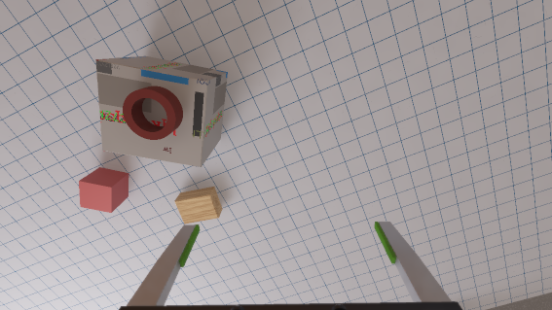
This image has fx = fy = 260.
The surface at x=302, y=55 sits 12.6 in from the camera.
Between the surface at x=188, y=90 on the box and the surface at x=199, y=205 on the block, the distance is 7.5 in.
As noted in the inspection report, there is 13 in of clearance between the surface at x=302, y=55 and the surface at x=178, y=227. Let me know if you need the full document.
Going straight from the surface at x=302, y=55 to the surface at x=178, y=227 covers 13 in.
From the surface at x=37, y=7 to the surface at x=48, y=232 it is 13.6 in.
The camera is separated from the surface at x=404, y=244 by 4.9 in.
